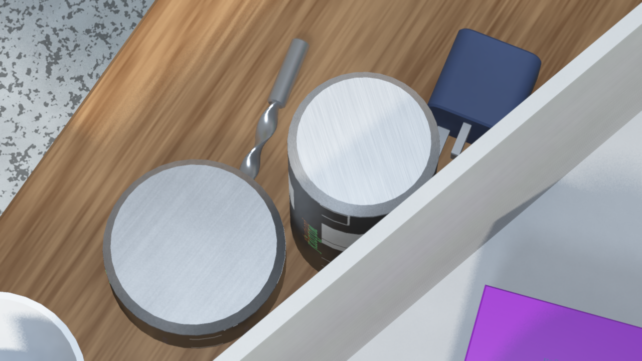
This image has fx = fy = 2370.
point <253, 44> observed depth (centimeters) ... 116.2
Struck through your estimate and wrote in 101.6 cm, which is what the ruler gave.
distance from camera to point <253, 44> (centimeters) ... 101.6
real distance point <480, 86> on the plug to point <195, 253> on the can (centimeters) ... 13.7
